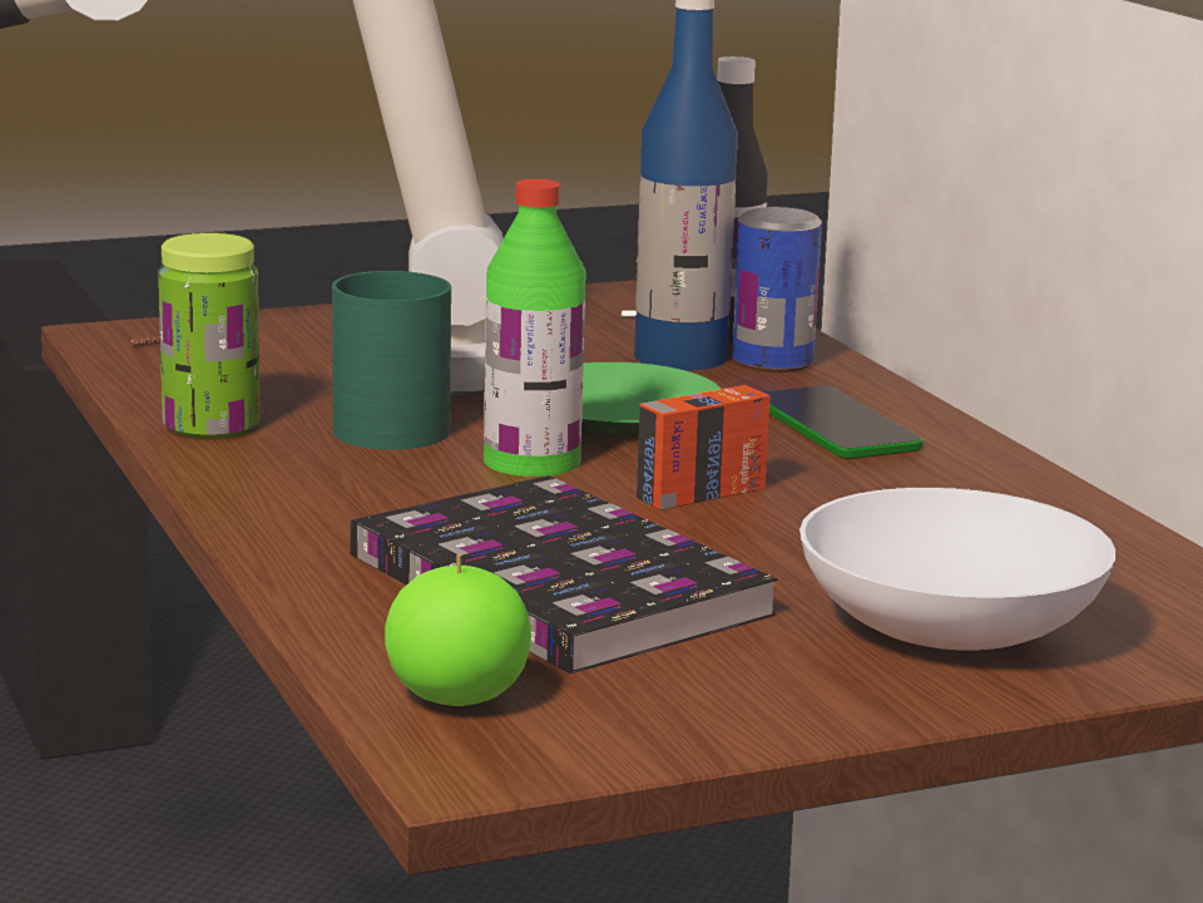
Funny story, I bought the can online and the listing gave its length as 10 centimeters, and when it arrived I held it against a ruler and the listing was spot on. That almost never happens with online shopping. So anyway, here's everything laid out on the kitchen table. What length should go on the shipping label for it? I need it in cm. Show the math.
Real size = 10.0 cm, as given
Answer: 10.0 cm
